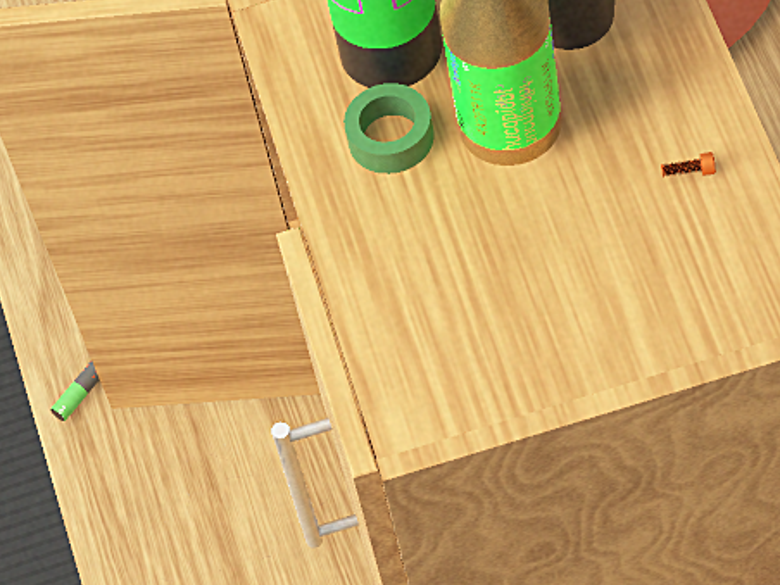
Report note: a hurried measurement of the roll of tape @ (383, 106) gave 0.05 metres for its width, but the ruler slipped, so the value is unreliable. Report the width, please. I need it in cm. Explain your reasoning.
Distance from the camera ≈ 158.0 cm
Edges: (348, 137), (431, 119)
Span in the image = √((431 - 348)² + (137 - 119)²) = 85 px
Focal length ≈ 2820 px
Physical span = distance from the camera × span in the image / focal length = 158.0 × 85 / 2820 = 4.8 cm
